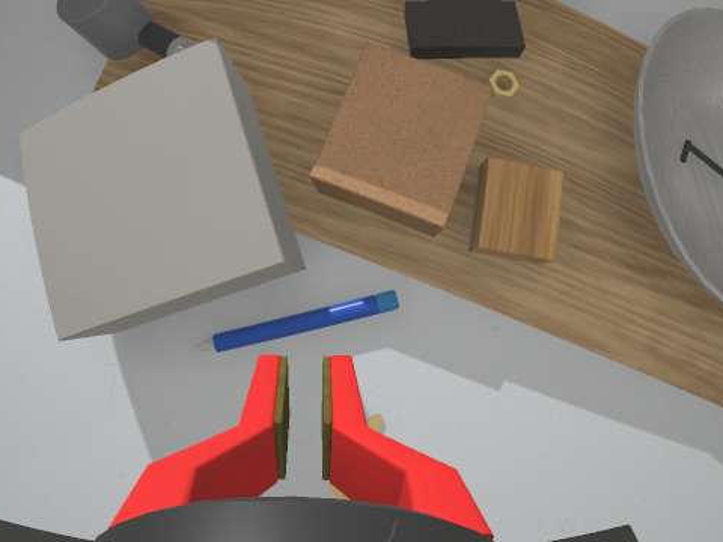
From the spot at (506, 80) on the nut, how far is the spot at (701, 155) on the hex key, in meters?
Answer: 0.14
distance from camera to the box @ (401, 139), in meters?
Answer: 0.22
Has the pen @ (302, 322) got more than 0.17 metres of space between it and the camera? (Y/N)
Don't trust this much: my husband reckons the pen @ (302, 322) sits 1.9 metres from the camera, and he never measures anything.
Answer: Y
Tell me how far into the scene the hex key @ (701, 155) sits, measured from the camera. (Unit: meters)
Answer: 0.25
